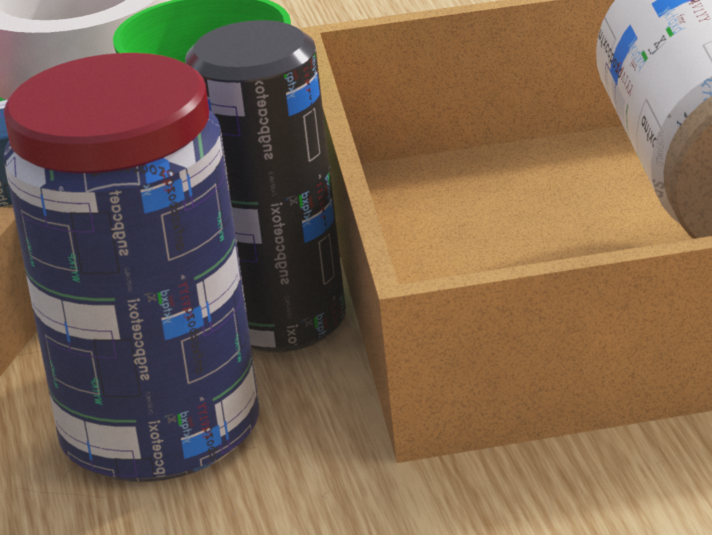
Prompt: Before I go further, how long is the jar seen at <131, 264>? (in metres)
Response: 0.166 m

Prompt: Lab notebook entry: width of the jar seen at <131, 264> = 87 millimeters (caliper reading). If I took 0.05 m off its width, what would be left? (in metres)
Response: 0.037 m

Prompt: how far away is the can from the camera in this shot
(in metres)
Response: 1.005 m

